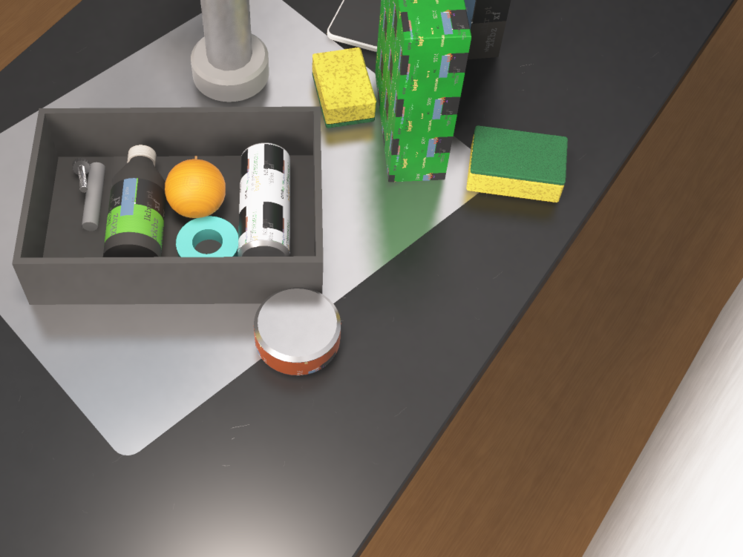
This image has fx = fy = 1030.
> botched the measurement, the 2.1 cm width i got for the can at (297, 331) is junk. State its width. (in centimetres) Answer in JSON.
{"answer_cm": 8.3}
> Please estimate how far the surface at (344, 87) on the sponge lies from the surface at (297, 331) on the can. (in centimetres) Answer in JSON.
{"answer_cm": 32.2}
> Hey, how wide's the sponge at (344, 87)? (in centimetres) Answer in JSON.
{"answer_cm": 6.1}
